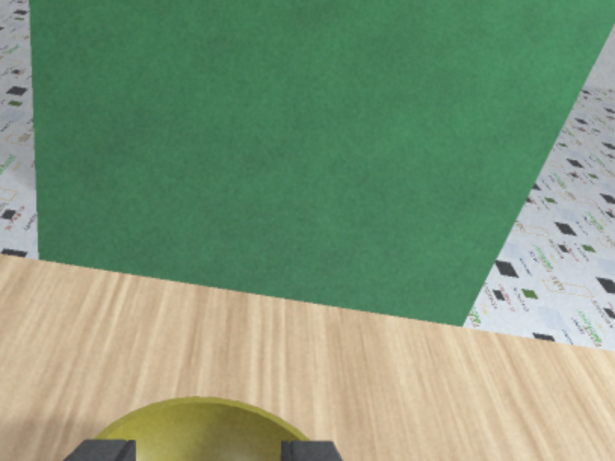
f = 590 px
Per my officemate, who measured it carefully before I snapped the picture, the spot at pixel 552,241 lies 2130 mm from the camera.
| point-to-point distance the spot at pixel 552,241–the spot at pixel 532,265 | 235 mm |
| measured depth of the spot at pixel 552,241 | 2130 mm |
